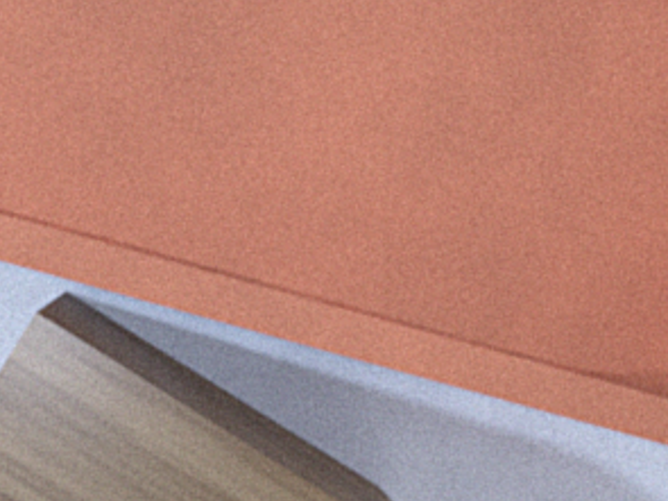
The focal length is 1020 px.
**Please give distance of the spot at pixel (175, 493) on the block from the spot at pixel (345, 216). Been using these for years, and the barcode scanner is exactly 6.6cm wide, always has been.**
Approx. 7.1cm.

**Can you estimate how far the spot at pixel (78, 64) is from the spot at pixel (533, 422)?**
Approx. 11.2cm.

